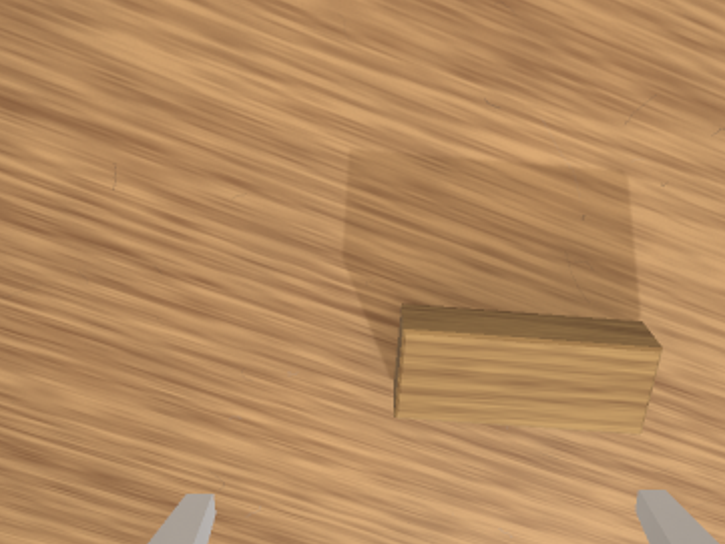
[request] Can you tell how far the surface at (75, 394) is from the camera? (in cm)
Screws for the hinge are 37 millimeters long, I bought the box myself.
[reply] Roughly 29.9 cm.
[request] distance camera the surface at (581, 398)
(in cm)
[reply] Roughly 26.6 cm.
